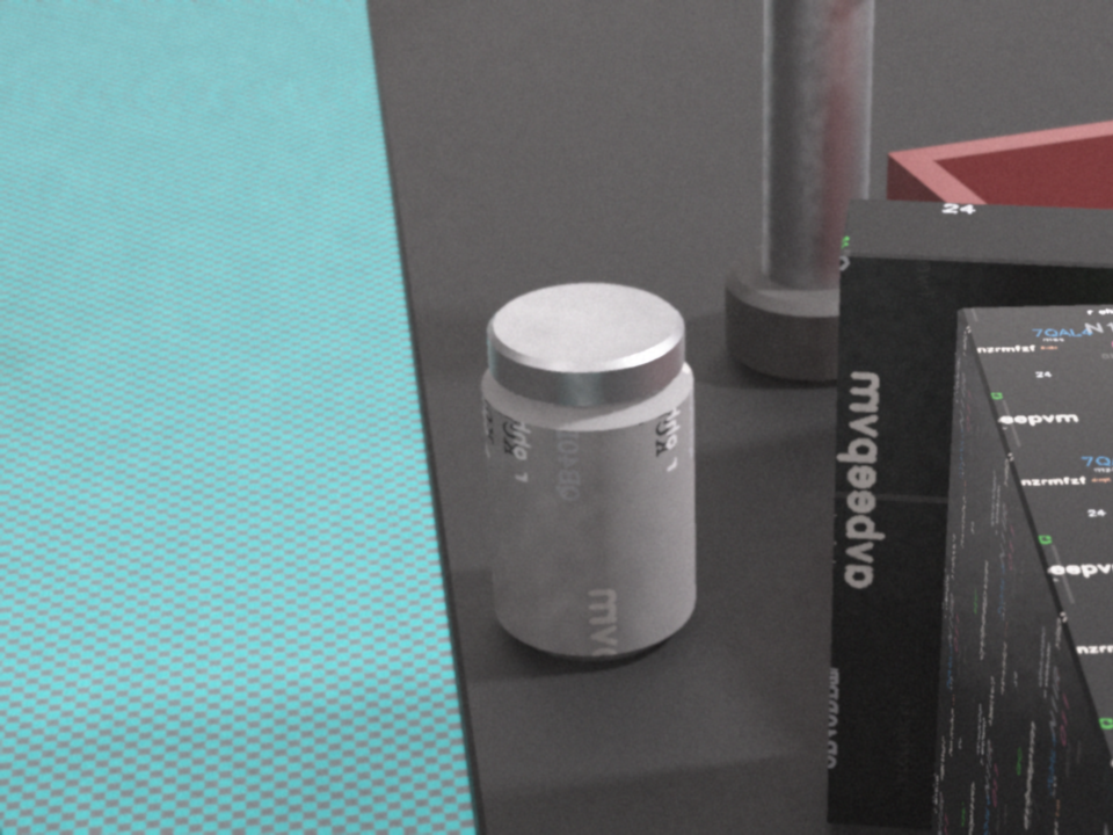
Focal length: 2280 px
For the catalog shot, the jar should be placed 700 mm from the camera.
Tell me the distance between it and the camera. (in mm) 674 mm
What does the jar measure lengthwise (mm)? 116 mm
